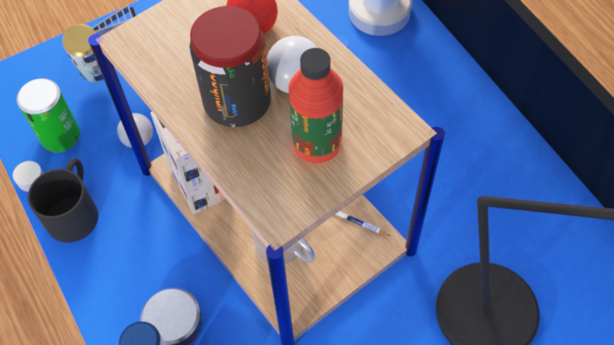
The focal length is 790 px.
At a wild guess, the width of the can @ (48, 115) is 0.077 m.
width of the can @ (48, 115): 0.065 m
